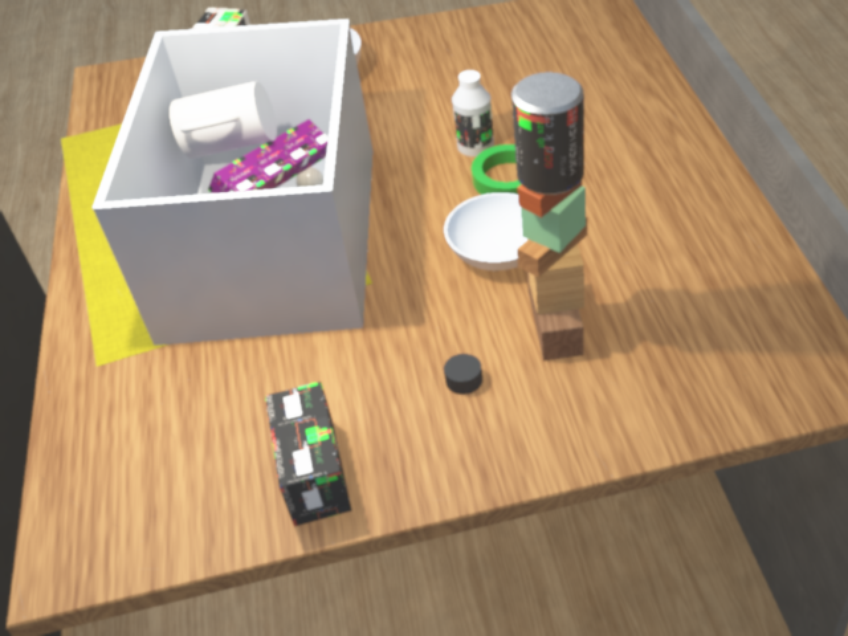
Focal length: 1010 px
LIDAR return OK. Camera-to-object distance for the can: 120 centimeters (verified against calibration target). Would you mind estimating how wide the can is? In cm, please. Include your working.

Distance from the camera: about 120.0 cm (as stated)
Edges: (514, 133), (583, 133)
Apparent size = 583 - 514 = 69 px
Real size = distance from the camera * apparent size / focal length = 120.0 * 69 / 1010 = 8.2 cm
